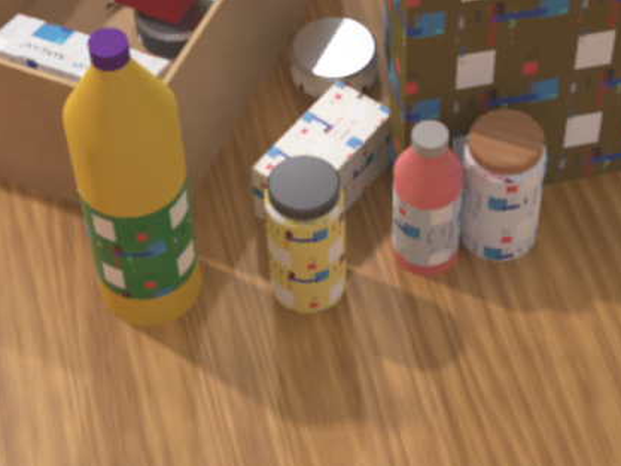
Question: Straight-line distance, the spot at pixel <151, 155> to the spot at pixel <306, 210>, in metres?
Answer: About 0.14m.

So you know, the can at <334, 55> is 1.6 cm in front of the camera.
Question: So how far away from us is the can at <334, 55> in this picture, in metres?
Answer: That 1.6 cm doesn't fit this picture. I'd estimate 1.6m.

